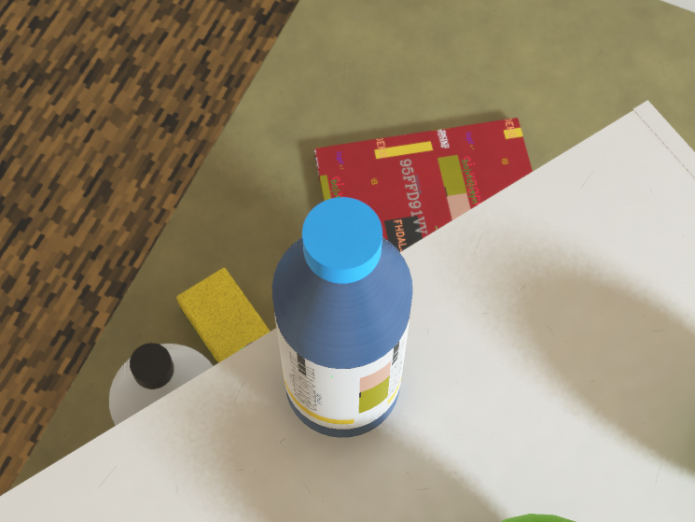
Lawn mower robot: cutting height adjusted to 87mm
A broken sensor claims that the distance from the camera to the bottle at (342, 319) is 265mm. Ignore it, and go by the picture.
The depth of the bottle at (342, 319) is 460mm.
